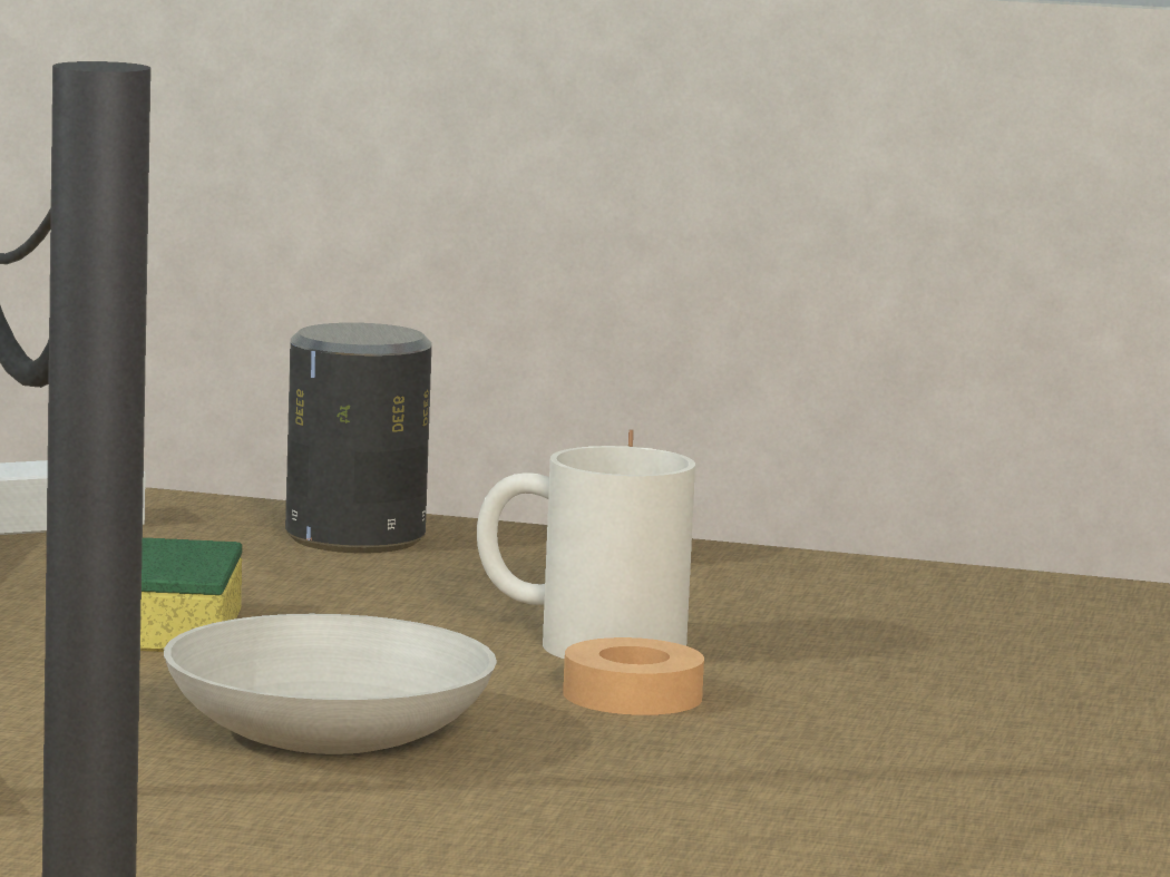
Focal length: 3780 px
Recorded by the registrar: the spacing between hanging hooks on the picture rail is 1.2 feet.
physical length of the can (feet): 0.4
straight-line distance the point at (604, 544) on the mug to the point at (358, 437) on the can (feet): 0.8
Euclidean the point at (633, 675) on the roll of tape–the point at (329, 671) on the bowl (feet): 0.4
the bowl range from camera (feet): 5.5
